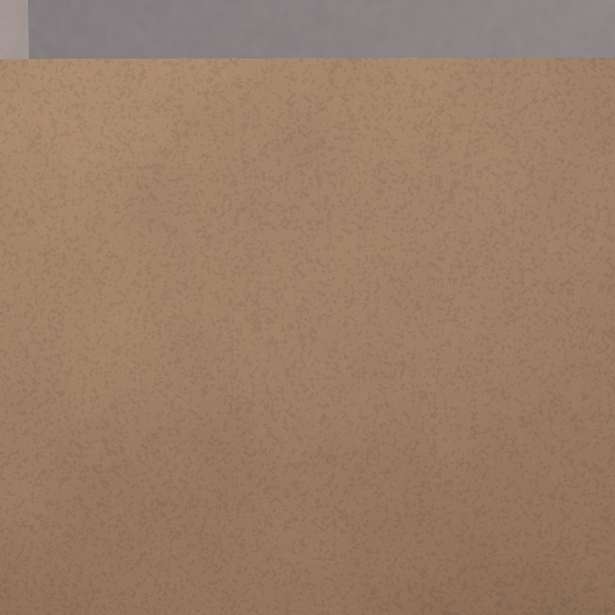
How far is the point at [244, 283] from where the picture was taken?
289 mm
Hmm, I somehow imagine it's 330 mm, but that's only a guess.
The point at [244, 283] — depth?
289 mm
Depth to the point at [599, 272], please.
281 mm
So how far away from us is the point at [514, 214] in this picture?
281 mm
